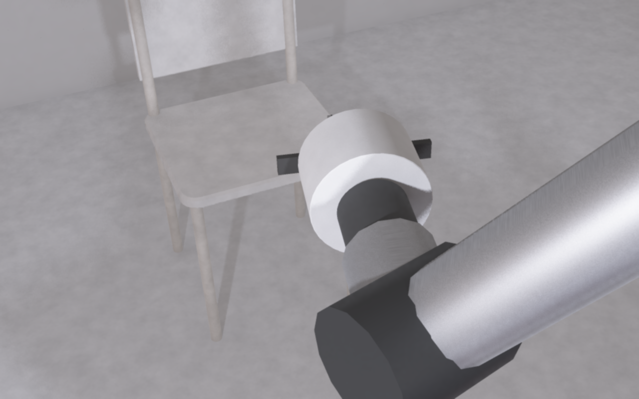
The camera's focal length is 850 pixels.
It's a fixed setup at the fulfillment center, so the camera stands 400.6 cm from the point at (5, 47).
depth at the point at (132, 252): 327.9 cm.
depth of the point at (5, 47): 400.6 cm.
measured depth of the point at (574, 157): 367.9 cm.
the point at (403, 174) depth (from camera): 75 cm.
